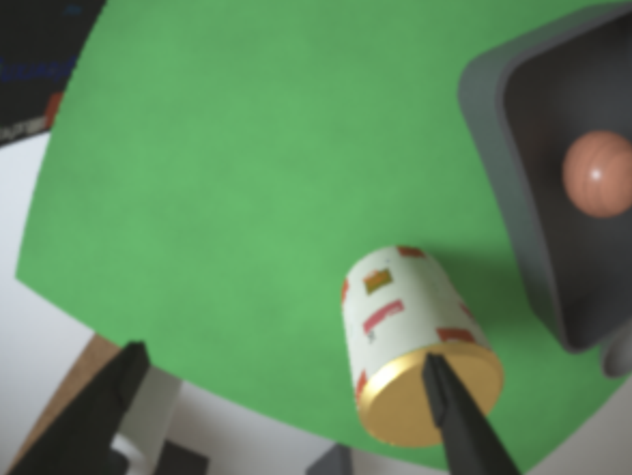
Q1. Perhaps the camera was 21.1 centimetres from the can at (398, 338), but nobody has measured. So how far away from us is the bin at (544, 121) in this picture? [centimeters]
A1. It's about 22.3 centimetres away.

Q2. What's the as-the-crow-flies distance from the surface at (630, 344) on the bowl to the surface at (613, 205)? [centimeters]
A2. 22.2 centimetres

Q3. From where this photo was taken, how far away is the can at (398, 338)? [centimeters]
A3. I'd say 17.3 centimetres.

